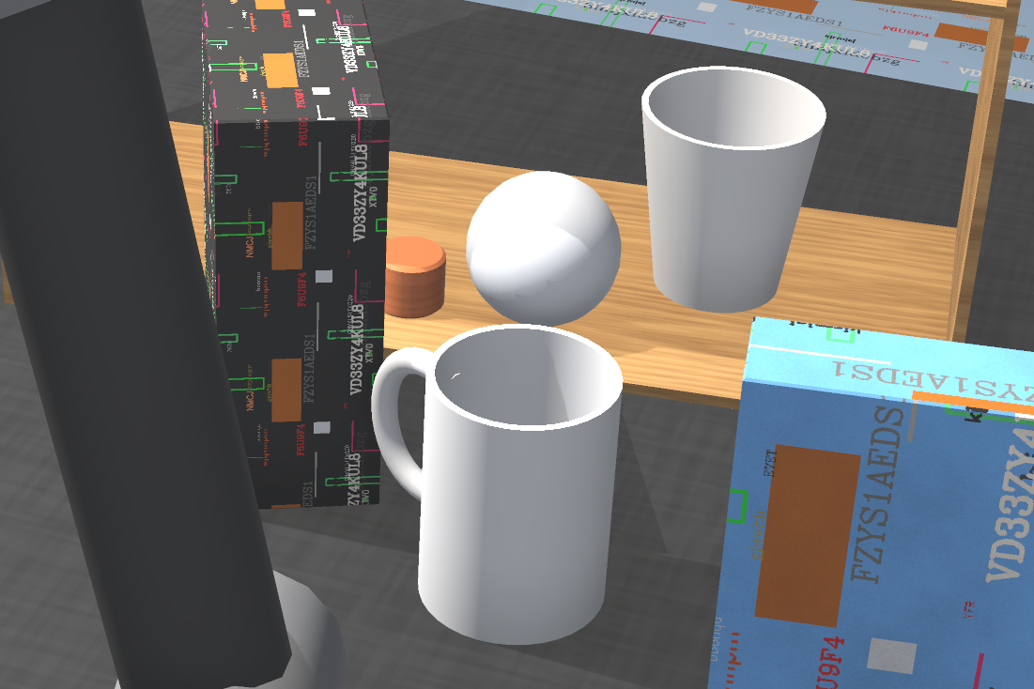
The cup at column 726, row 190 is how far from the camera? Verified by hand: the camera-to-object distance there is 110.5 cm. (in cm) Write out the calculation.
Depth: about 110.5 cm, as given
There's nothing to calculate: the depth is 110.5 cm.
